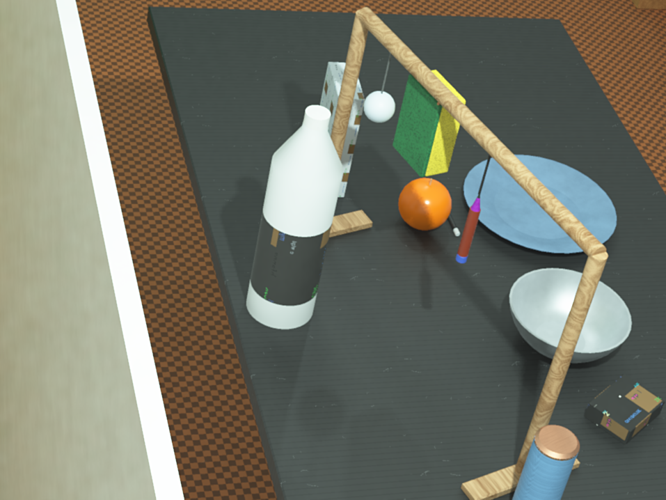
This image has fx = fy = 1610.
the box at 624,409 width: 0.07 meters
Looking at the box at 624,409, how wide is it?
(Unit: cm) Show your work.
Real size ≈ 7.0 cm (given)
So the width is 7.0 cm.
